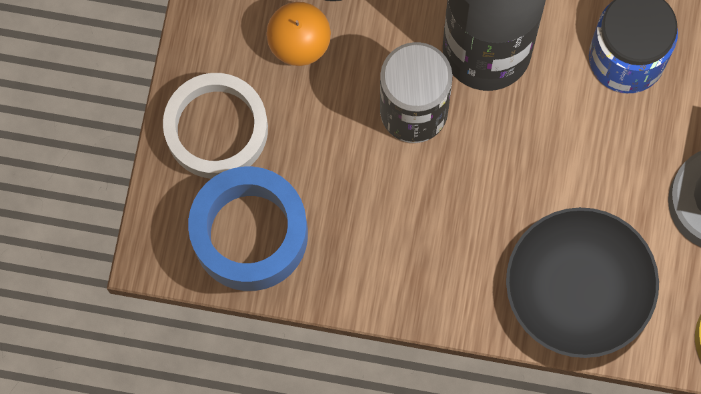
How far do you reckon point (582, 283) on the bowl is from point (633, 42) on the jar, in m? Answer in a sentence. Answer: Point (582, 283) on the bowl and point (633, 42) on the jar are 0.23 m apart.
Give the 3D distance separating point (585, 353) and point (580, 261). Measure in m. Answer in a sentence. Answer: The straight-line distance between point (585, 353) and point (580, 261) is 0.1 m.
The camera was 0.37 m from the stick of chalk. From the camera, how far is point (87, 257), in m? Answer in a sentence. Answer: The z-distance from the camera to point (87, 257) is 2.57 m.
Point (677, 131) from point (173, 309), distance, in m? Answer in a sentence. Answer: A straight line from point (677, 131) to point (173, 309) would be 0.84 m long.
